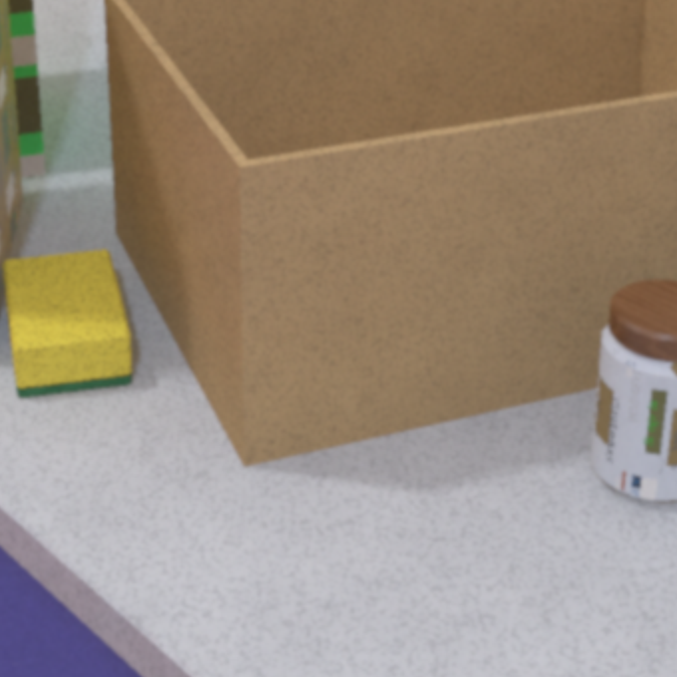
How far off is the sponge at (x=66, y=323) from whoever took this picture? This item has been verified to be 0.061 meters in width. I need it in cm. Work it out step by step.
Physical size ~ 6.1 cm (given)
Opposite edges: (11, 329), (123, 316)
Apparent size = sqrt((123 - 11)**2 + (329 - 316)**2) = 113 px
Focal length ~ 1600 px
Distance = focal length * physical size / apparent size = 1600 * 6.1 / 113 = 86.4 cm
